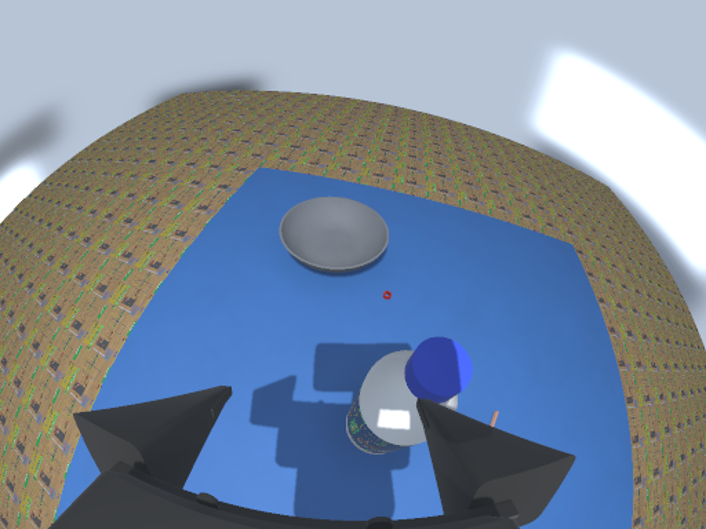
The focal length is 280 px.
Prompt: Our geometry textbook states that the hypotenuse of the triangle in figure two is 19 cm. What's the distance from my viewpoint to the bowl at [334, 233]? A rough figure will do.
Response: Around 39 cm.

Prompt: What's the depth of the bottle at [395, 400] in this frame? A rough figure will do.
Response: Around 13 cm.

